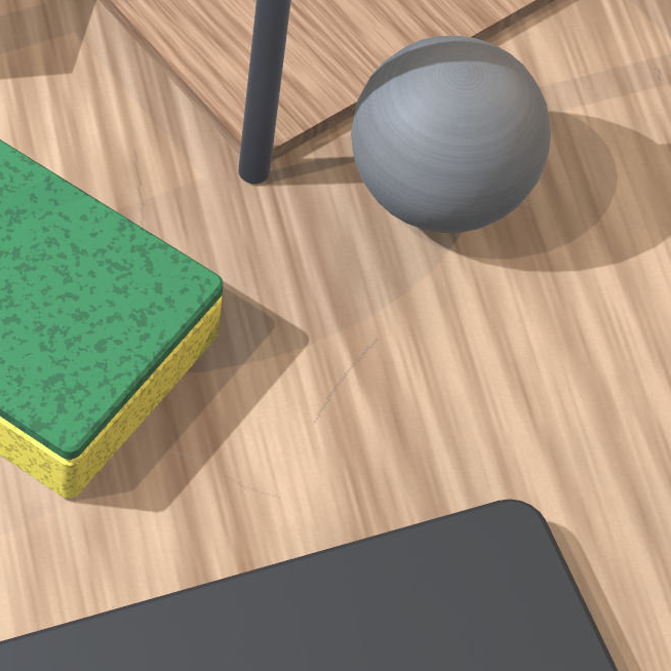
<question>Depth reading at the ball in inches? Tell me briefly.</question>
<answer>Approximately 29.8 inches.</answer>
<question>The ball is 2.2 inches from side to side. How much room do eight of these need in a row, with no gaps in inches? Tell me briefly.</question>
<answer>It works out to 17.6 inches.</answer>
